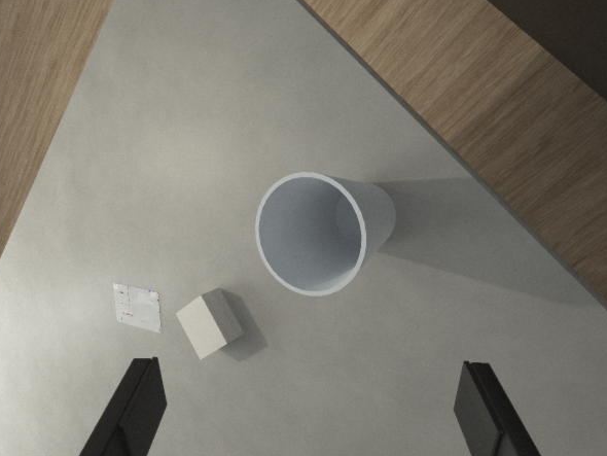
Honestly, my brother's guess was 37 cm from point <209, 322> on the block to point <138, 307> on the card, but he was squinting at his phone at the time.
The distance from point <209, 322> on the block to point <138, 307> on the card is 15.1 cm.
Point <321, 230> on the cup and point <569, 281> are 18.2 cm apart.
